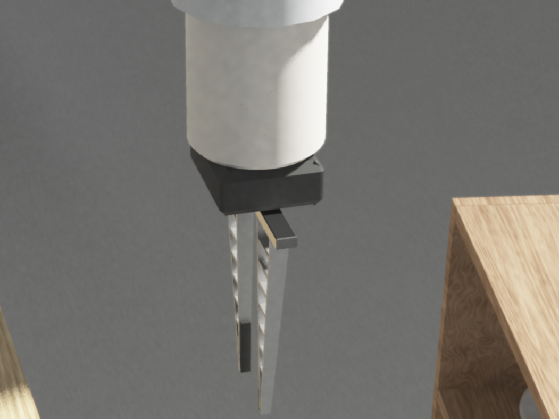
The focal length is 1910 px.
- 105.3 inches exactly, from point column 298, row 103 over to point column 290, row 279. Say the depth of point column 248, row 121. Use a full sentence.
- Point column 248, row 121 is at a depth of 40.1 inches.
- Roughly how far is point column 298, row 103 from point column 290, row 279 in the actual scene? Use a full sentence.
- Point column 298, row 103 and point column 290, row 279 are 105.3 inches apart.
